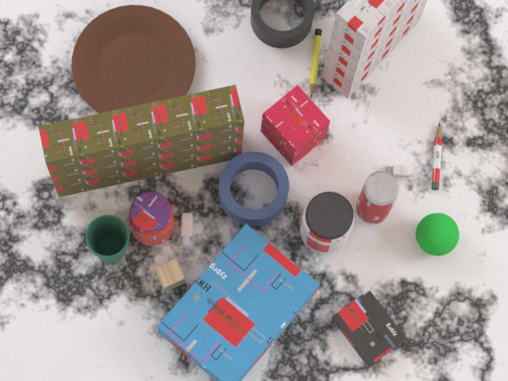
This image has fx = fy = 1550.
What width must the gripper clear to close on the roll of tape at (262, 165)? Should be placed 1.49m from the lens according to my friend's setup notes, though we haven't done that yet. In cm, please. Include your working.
Distance: about 240.0 cm
Endpoints: (218, 189), (289, 189)
Apparent size = 289 - 218 = 71 px
Physical size = distance * apparent size / focal length = 240.0 * 71 / 1550 = 11.0 cm
